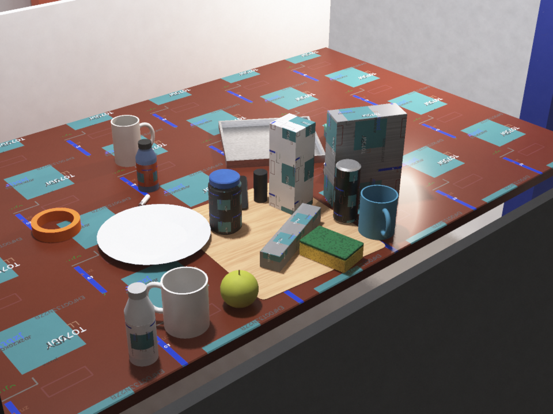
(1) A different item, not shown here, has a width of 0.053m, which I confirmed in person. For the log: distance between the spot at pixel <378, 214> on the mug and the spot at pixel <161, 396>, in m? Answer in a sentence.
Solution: Between the spot at pixel <378, 214> on the mug and the spot at pixel <161, 396>, the distance is 1.136m.
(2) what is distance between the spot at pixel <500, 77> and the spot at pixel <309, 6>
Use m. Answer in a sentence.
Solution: As the crow flies, the spot at pixel <500, 77> to the spot at pixel <309, 6> is 1.942m.
